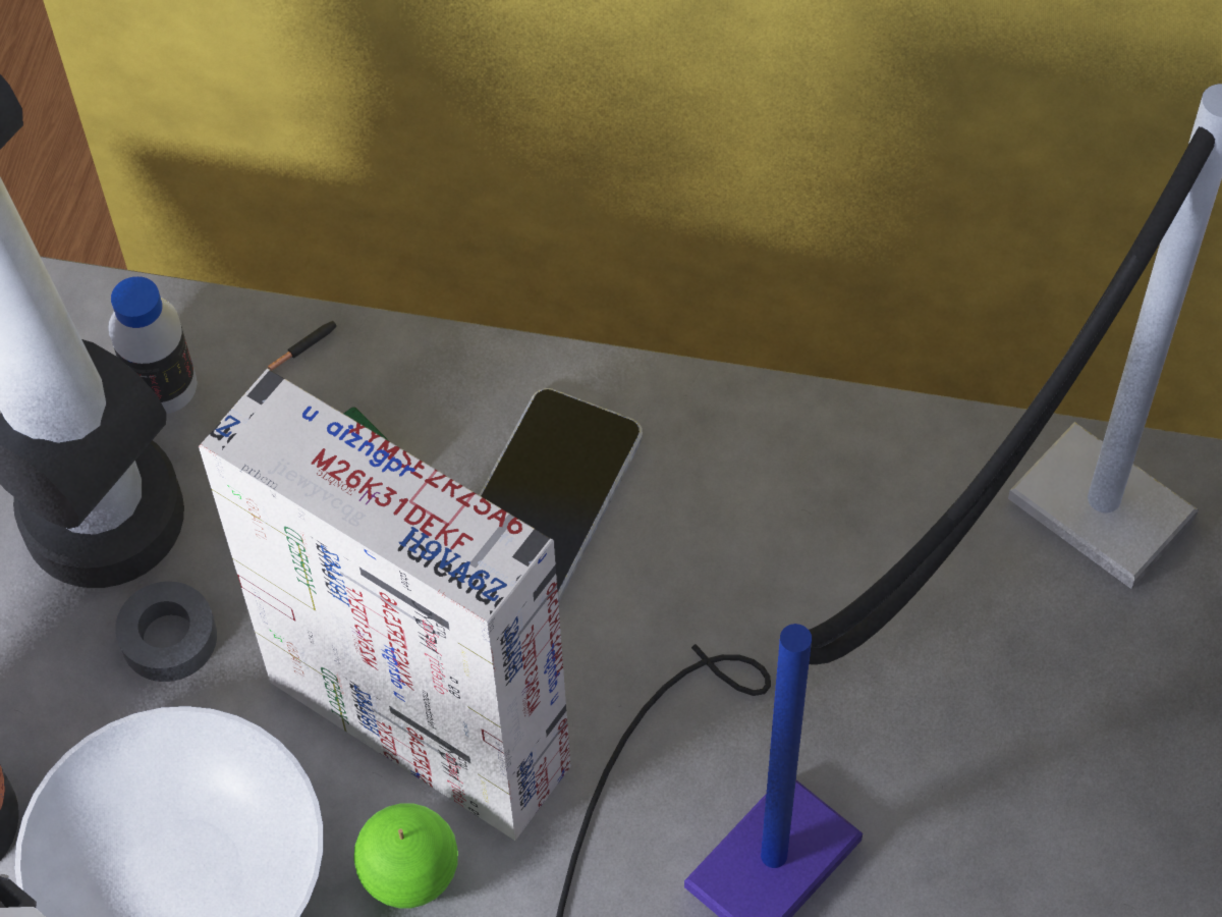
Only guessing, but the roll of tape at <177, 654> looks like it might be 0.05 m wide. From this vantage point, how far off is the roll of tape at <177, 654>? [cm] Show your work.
Actual span ≈ 5.8 cm
Edges: (121, 649), (211, 613)
Apparent span = √((211 − 121)² + (649 − 613)²) = 97 px
Focal length ≈ 2620 px
Distance from the camera = focal length × actual span / apparent span = 2620 × 5.8 / 97 = 156.7 cm
